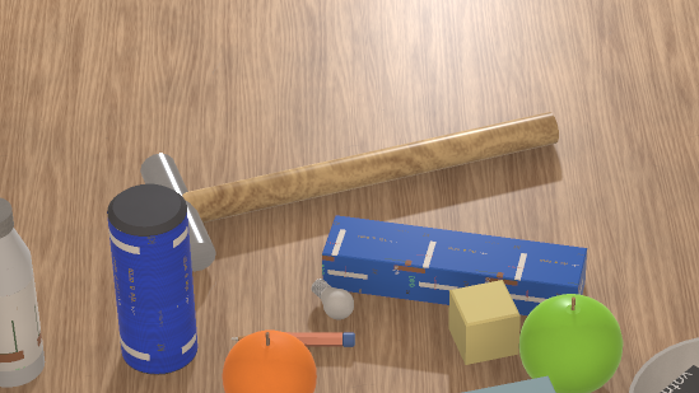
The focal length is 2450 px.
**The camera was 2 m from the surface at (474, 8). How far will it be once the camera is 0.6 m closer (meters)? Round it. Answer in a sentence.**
Going by the figure you gave, it's 1.4 m.

